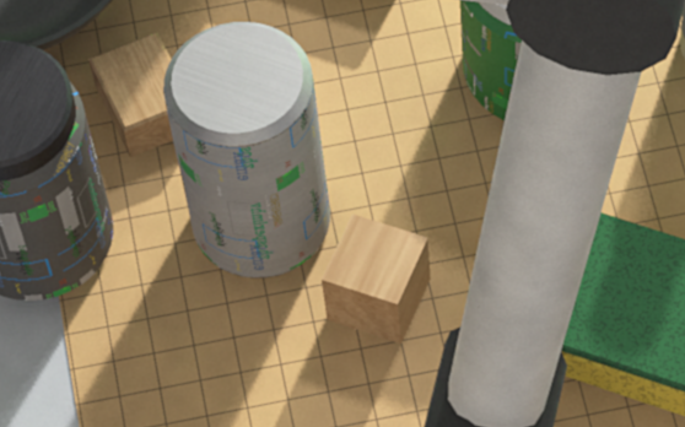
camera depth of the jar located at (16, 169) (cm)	117.4
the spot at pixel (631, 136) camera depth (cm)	129.7
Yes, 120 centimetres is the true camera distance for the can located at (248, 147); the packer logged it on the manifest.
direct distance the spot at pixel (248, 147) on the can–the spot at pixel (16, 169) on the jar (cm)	10.4
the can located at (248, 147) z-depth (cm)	120
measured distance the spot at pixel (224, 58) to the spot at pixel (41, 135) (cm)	8.9
